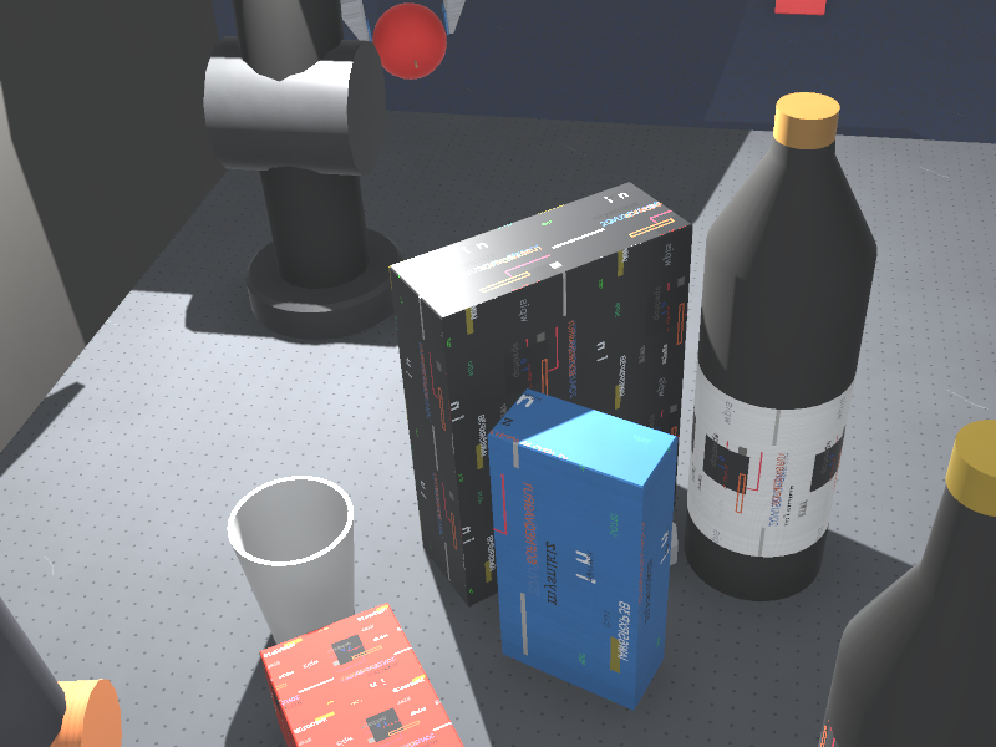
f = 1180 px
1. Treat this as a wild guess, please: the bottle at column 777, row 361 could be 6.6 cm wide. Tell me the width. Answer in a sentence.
The bottle at column 777, row 361 measures 8.4 cm across.
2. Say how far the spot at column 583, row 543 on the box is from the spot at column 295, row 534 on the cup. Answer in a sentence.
The spot at column 583, row 543 on the box and the spot at column 295, row 534 on the cup are 20.1 cm apart.
